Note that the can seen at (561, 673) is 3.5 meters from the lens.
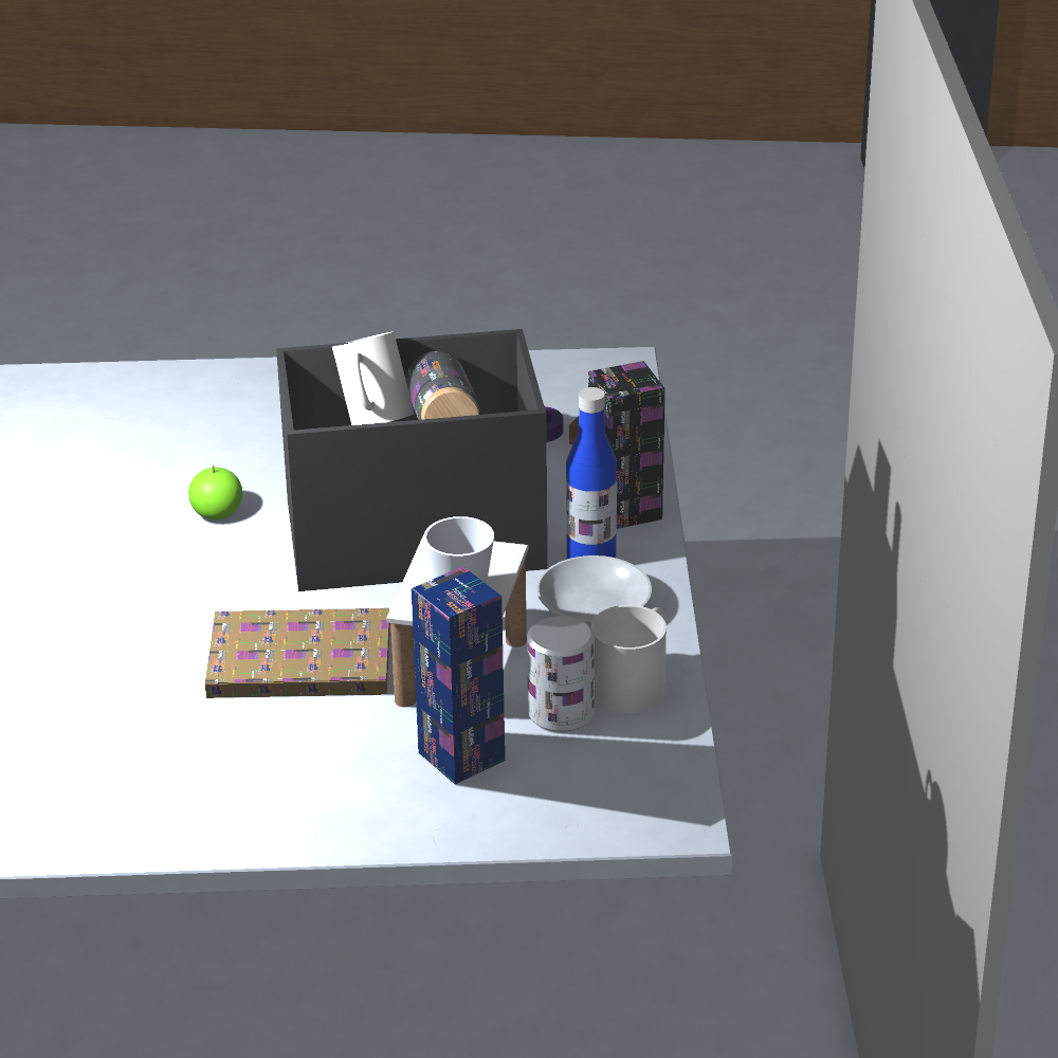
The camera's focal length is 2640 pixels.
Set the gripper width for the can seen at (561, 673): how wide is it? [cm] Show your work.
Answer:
Depth ≈ 350.0 cm (your figure)
Edges: (528, 673), (594, 673)
Apparent size = 594 − 528 = 66 px
True size = depth × apparent size ÷ focal length = 350.0 × 66 ÷ 2640 = 8.8 cm
